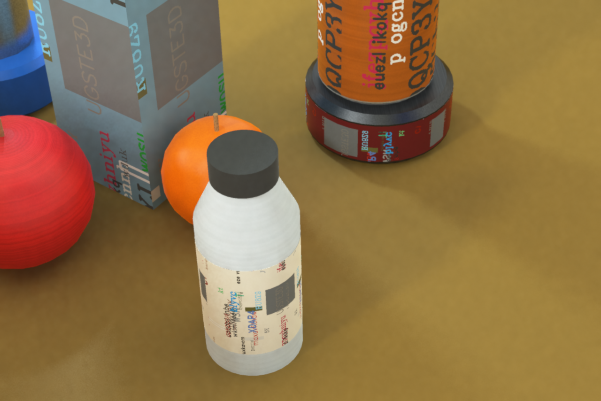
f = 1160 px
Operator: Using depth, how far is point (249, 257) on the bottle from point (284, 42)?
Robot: 11.4 inches.
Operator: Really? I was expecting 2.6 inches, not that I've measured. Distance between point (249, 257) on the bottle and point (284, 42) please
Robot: 11.4 inches.
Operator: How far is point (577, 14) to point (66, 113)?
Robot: 13.8 inches.
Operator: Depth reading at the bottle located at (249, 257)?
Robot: 19.4 inches.
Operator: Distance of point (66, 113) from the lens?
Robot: 24.7 inches.
